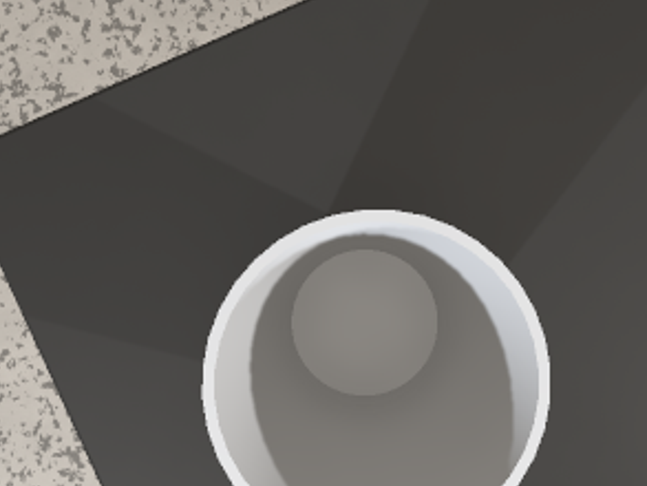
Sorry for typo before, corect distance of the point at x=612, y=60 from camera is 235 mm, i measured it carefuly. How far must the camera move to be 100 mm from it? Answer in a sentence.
That would be 135 mm.
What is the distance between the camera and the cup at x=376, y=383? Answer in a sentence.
That's 238 mm.
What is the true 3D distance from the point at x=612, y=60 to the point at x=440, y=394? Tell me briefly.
108 mm
